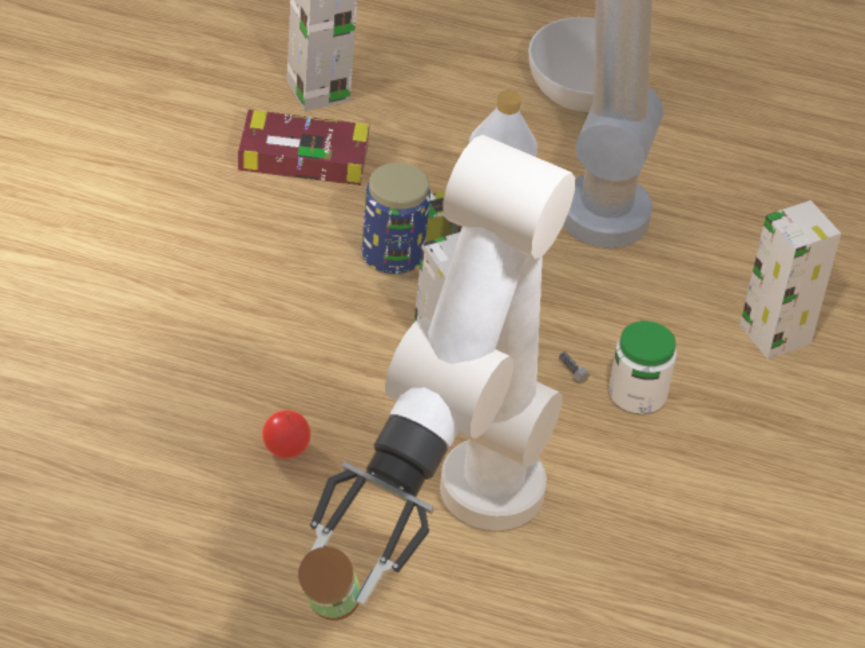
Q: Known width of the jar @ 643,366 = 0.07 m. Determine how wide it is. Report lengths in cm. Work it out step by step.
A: Physical size ≈ 7.0 cm (your figure)
There's nothing to calculate: the width is 7.0 cm.
